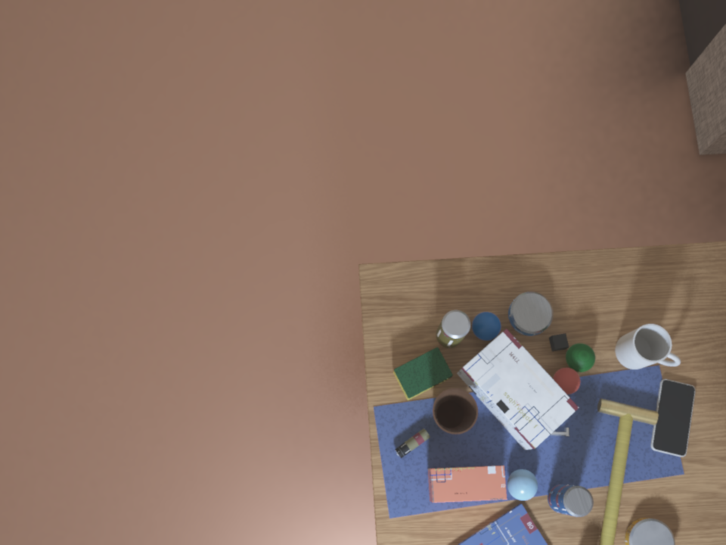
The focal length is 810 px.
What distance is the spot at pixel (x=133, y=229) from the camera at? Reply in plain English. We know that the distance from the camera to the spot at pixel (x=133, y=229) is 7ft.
The distance from the camera to the spot at pixel (x=133, y=229) is 7ft.

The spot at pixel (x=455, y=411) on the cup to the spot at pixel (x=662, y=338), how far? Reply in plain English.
The Euclidean distance from the spot at pixel (x=455, y=411) on the cup to the spot at pixel (x=662, y=338) measures 1ft.

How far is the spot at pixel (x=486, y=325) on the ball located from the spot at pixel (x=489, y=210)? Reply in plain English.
The direct distance between the spot at pixel (x=486, y=325) on the ball and the spot at pixel (x=489, y=210) works out to 3ft.

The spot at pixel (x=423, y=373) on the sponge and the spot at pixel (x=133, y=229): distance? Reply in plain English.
From the spot at pixel (x=423, y=373) on the sponge to the spot at pixel (x=133, y=229) it is 4ft.

